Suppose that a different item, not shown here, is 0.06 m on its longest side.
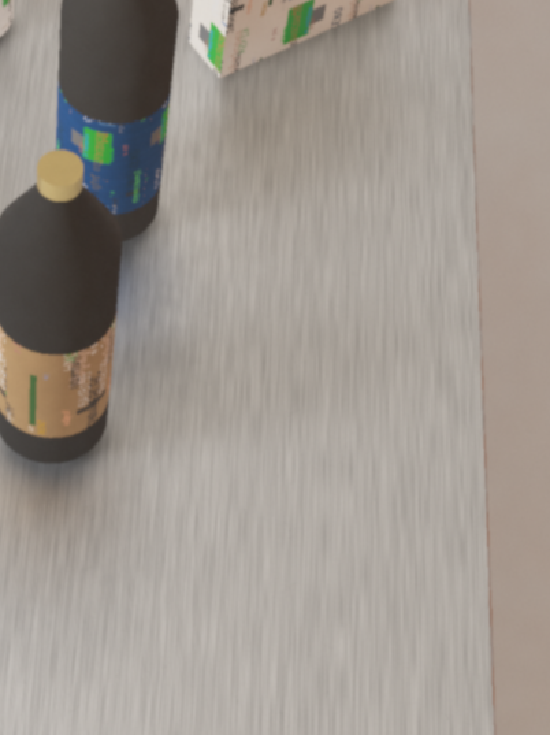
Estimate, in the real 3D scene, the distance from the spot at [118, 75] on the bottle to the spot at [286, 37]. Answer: 0.33 m.
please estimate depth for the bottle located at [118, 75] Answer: 1.4 m.
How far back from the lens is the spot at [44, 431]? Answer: 1.42 m.
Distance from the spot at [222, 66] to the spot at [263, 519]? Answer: 0.44 m.
